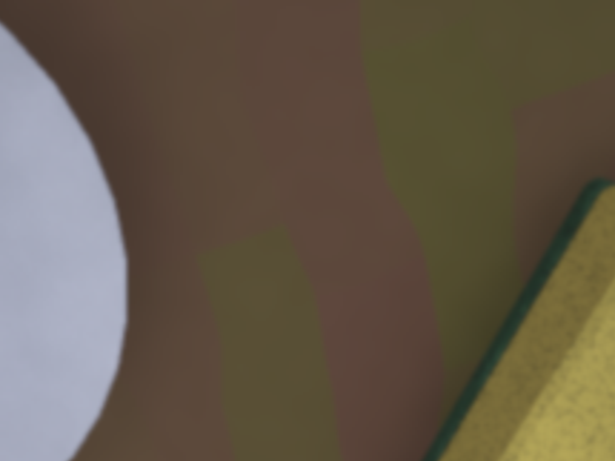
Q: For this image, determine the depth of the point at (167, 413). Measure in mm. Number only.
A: 200
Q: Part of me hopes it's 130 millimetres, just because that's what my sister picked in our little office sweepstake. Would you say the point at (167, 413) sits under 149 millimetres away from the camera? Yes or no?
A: no
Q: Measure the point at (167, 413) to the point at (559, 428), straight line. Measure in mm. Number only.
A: 94
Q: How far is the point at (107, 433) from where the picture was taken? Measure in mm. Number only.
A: 198
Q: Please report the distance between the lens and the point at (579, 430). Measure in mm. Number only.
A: 190
